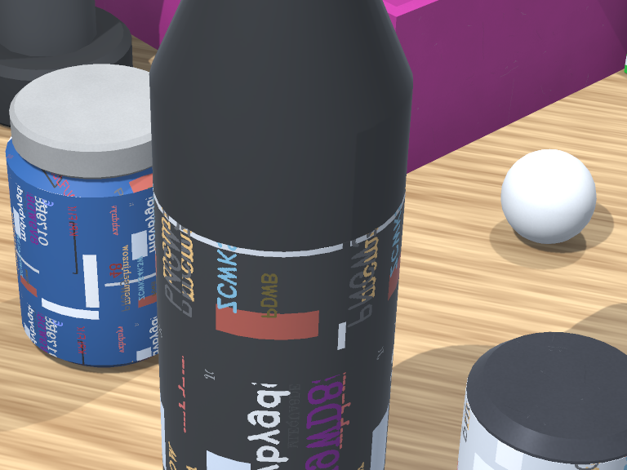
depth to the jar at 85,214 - 22.8 inches.
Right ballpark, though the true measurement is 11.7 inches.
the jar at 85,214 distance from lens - 11.7 inches.
